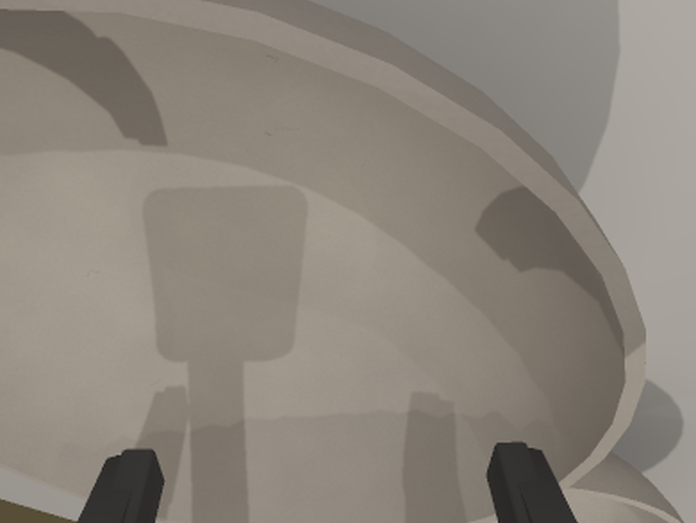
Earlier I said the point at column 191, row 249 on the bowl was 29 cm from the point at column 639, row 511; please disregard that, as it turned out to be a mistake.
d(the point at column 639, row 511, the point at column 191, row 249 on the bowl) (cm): 18.7
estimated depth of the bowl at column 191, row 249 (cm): 15.4
